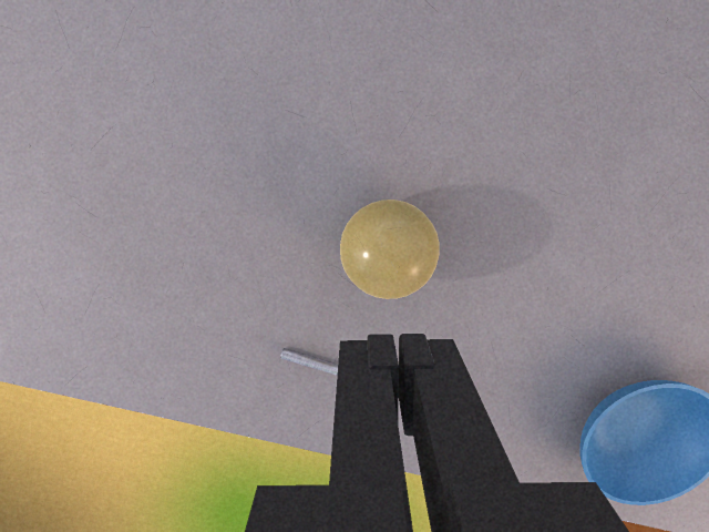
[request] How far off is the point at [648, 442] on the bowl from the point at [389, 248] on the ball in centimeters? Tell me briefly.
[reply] Looks like 26.4 cm.
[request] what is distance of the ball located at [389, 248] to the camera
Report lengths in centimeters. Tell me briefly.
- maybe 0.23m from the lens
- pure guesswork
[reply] Somewhere near 23.3 cm.
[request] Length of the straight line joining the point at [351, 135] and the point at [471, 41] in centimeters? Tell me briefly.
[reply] Looks like 8.4 cm.
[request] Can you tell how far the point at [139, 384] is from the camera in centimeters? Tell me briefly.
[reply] Depth: 31.8 cm.
